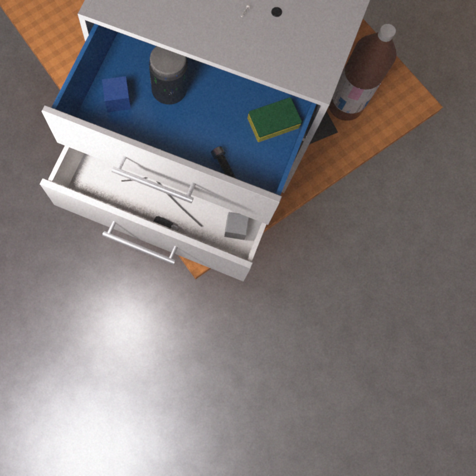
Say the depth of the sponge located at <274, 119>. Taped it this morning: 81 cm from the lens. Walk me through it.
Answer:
Distance from the camera = 81.0 cm, as given
There's nothing to calculate: the depth is 81.0 cm.
